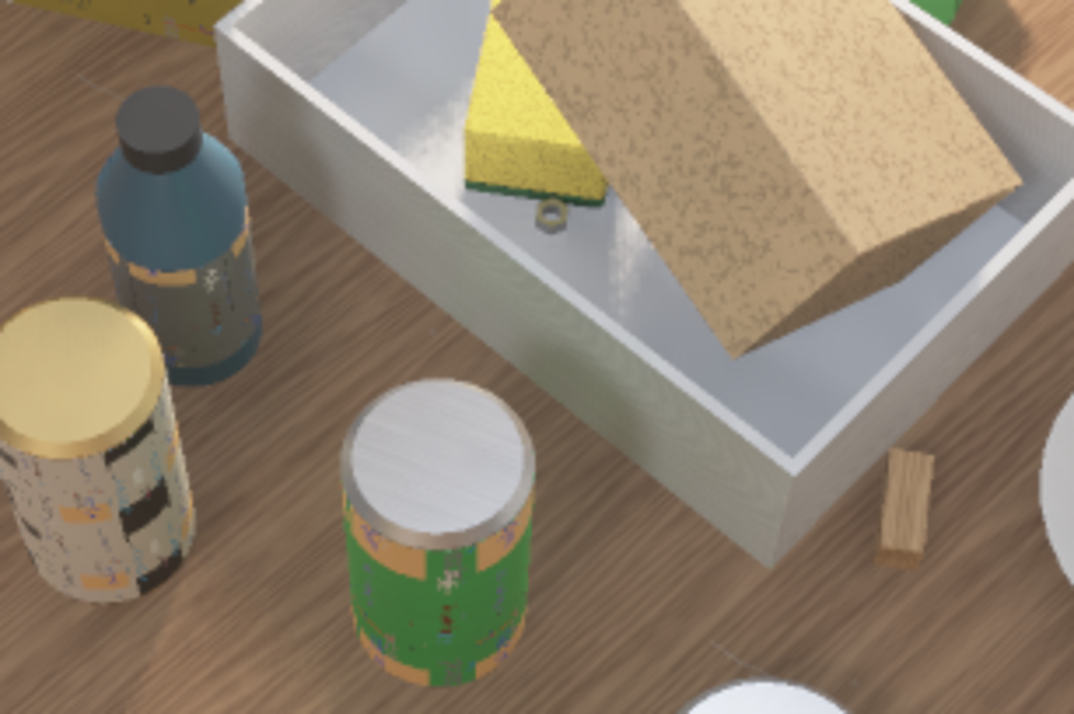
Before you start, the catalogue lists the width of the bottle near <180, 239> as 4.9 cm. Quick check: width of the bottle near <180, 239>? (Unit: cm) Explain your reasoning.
True span ≈ 4.9 cm (your figure)
Answer: 4.9 cm
